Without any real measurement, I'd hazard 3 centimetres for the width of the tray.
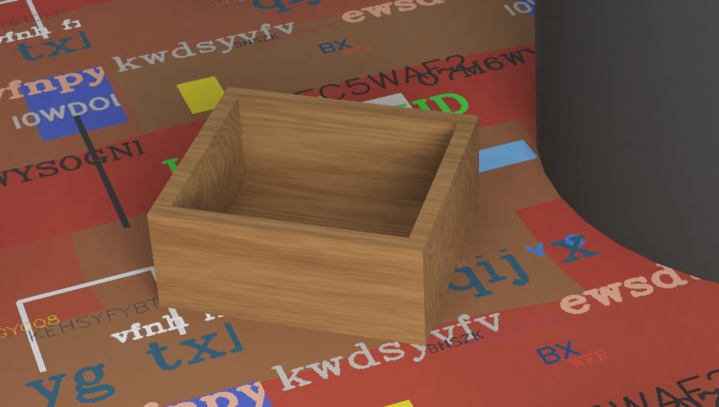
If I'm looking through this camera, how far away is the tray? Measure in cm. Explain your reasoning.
Physical size ≈ 10.8 cm
Edges: (163, 188), (468, 233)
Apparent size = √((468 − 163)² + (233 − 188)²) = 308 px
Focal length ≈ 1780 px
Distance from the camera = focal length × physical size ÷ apparent size = 1780 × 10.8 ÷ 308 = 62.4 cm
